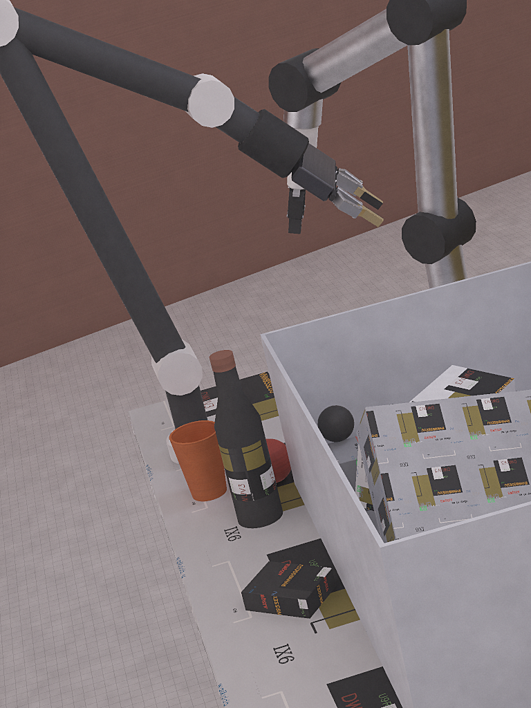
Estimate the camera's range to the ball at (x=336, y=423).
1.75m

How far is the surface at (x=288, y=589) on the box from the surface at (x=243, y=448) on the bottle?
0.23m

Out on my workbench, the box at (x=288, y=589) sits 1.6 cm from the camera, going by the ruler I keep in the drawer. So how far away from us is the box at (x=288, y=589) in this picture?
I think there's been a mix-up: it looks like 1.58m, not 1.6 cm.

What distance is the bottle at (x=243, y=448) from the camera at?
1.74m

